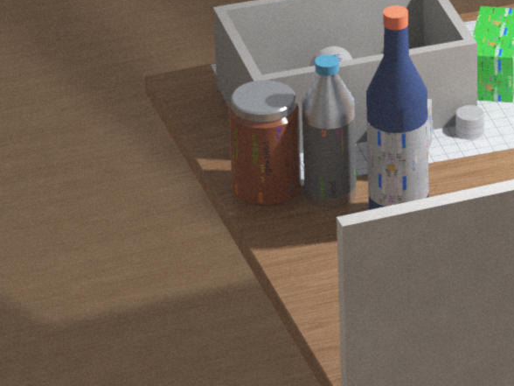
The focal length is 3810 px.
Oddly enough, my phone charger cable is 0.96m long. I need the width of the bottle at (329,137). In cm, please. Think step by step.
Depth: about 479.5 cm
Endpoints: (302, 132), (354, 131)
Span in pixels = sqrt((354 - 302)^2 + (132 - 131)^2) = 52 px
Real span = depth * span in pixels / focal length = 479.5 * 52 / 3810 = 6.5 cm
